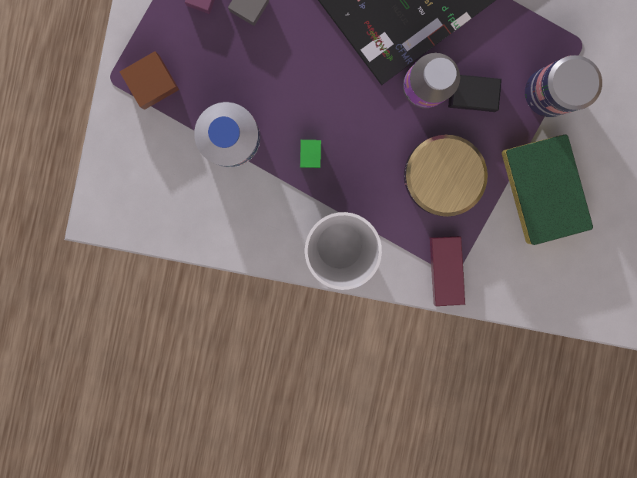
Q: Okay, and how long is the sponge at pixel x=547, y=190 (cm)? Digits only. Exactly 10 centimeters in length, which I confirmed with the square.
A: 10
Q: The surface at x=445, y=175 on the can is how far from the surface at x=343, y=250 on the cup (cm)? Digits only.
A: 13
